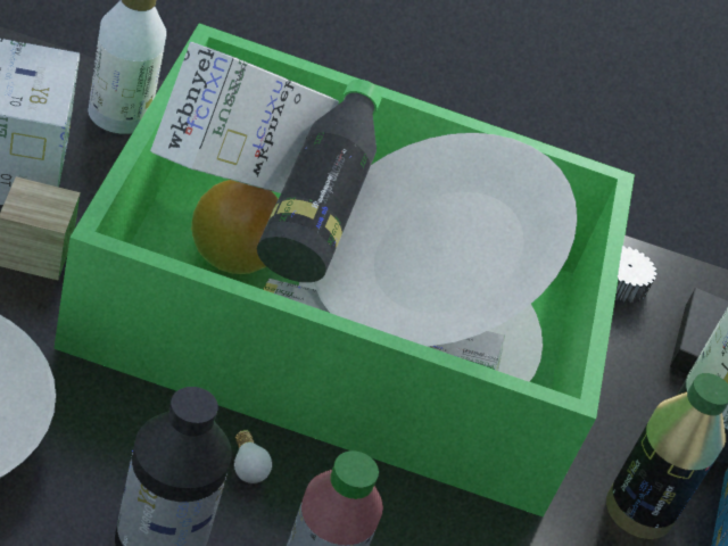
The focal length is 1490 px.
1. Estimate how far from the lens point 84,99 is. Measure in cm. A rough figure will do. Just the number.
138
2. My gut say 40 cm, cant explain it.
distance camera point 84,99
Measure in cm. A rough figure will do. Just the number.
138
